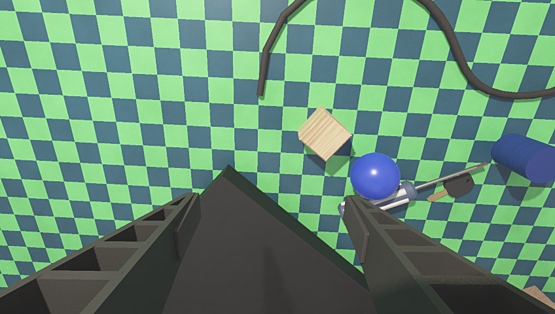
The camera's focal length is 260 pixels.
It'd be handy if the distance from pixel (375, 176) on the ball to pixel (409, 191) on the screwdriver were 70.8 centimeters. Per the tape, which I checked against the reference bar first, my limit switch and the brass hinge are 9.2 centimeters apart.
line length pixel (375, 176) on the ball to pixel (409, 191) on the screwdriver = 5.3 centimeters
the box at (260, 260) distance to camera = 27 centimeters
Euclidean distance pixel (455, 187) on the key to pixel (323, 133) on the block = 15.2 centimeters
